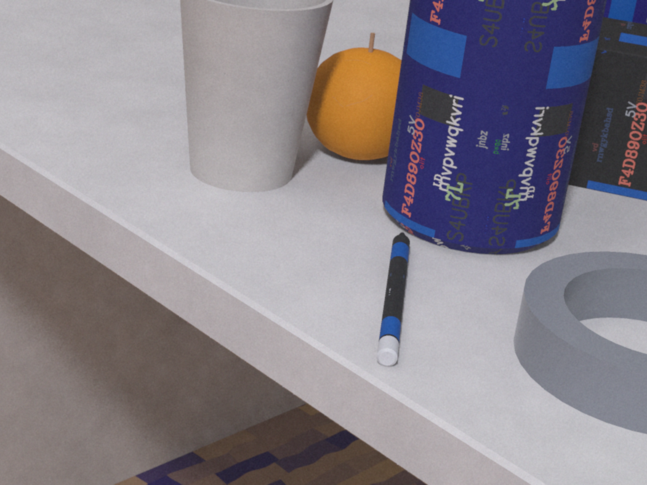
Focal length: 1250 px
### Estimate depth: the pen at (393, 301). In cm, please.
About 51.2 centimeters.

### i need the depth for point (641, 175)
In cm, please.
About 66.2 centimeters.

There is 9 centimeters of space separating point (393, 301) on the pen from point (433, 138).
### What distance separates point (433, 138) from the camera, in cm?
About 56.3 centimeters.

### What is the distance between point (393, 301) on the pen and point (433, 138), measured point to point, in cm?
9 centimeters.

